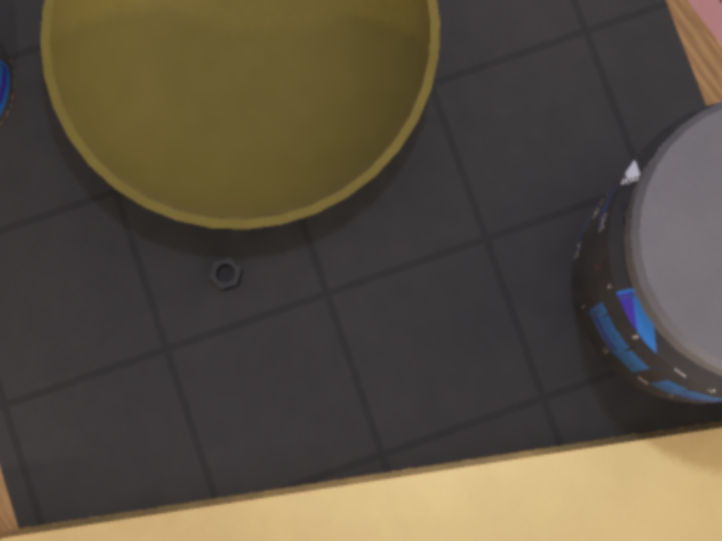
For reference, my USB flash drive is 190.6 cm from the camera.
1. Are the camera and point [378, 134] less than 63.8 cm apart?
Yes.
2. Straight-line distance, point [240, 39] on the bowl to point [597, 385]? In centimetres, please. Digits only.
17.2
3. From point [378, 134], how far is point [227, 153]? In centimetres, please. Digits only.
5.5
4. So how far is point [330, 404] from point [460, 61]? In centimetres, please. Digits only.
12.9
